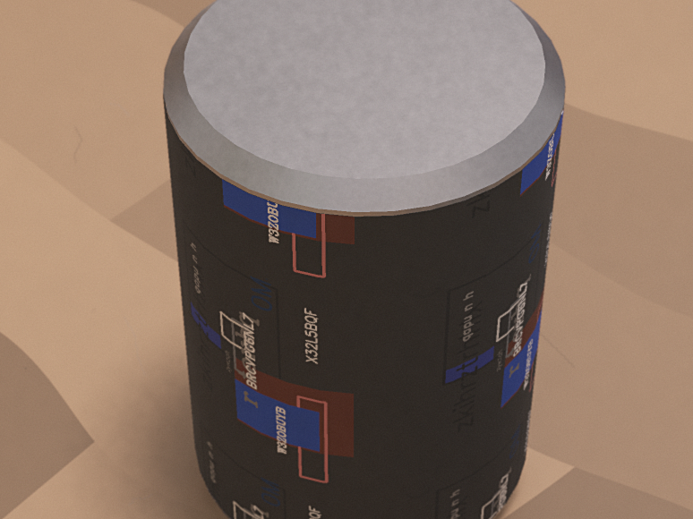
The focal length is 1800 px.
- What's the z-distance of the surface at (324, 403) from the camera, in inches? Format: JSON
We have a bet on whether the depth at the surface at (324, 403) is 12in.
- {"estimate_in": 13.4}
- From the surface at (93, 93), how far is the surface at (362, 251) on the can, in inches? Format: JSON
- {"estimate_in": 8}
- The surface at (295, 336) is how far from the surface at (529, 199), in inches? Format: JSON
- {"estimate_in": 1.9}
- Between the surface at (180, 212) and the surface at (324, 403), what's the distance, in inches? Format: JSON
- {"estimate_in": 1.8}
